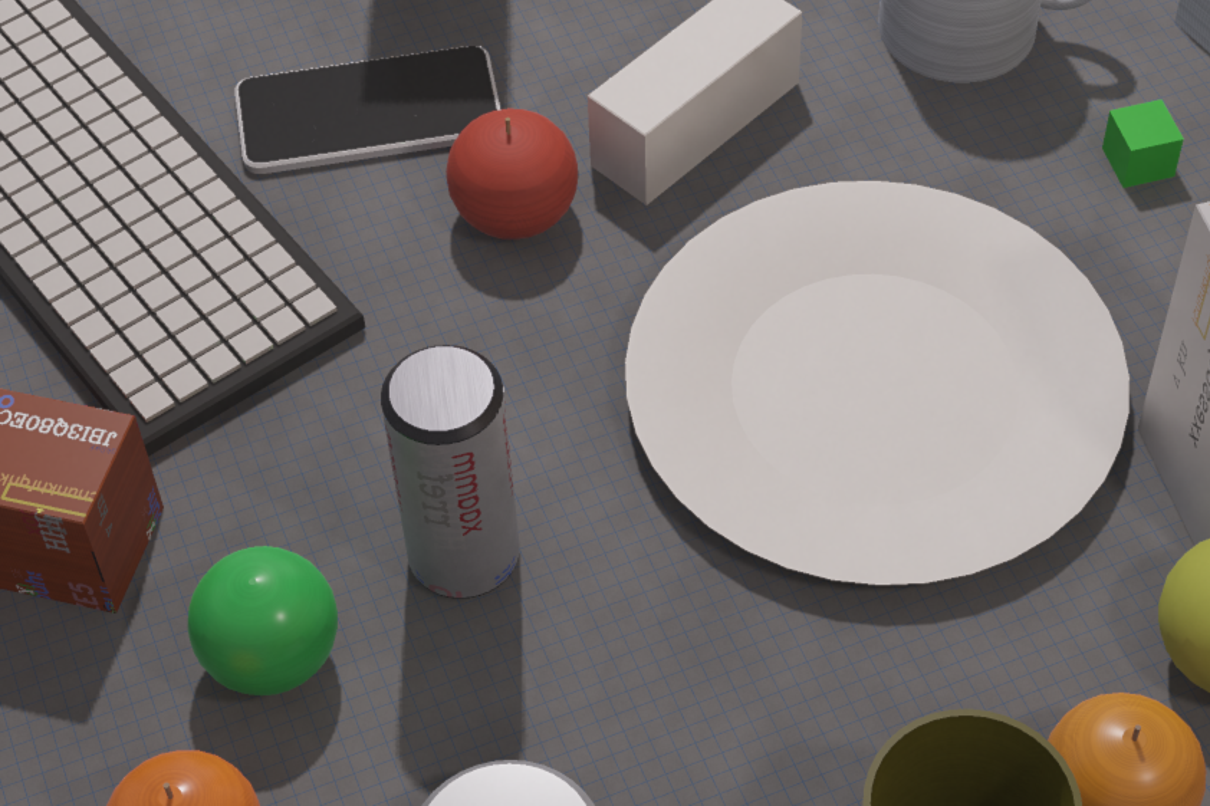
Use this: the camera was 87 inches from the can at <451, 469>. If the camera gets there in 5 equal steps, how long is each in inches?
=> 17.4
